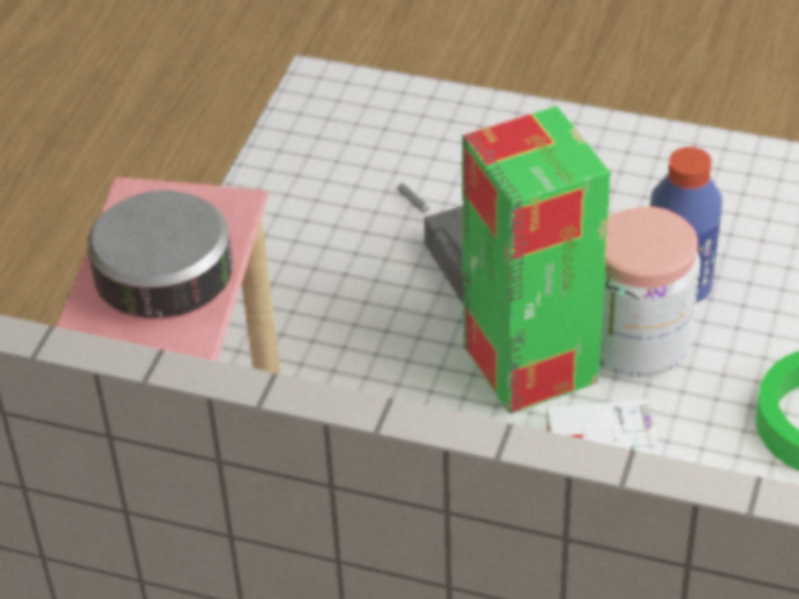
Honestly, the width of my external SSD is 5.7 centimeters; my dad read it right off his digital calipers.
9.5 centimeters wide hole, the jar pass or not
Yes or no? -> Yes.
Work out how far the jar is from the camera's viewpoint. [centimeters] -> 129.3 centimeters.
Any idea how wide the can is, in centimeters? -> 8.2 centimeters.
